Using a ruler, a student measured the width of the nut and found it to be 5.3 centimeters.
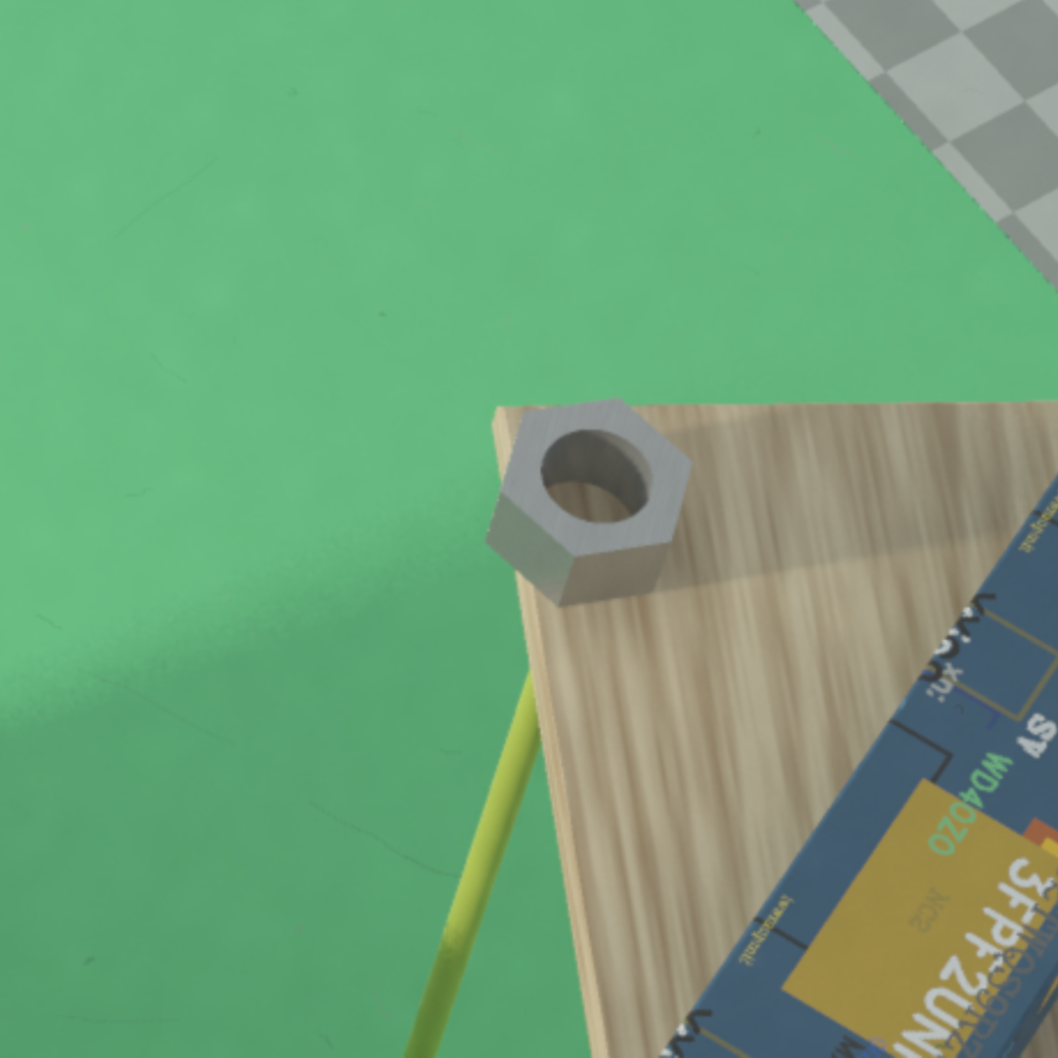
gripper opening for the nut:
5.3 centimeters
